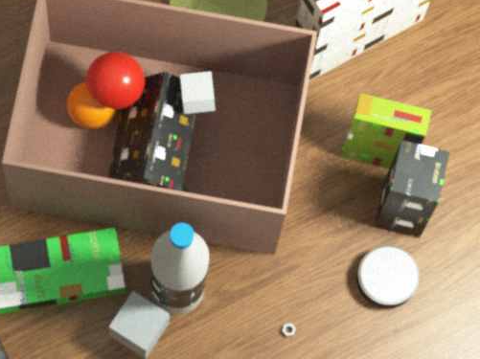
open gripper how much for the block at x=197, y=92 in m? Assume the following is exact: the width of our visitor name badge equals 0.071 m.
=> 0.04
